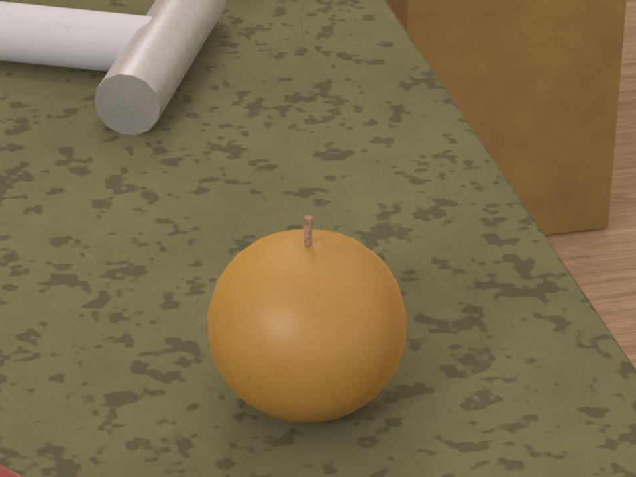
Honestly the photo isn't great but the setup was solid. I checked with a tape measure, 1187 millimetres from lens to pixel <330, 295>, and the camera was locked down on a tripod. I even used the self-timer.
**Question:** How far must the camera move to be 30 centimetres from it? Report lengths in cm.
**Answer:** 88.7 centimetres

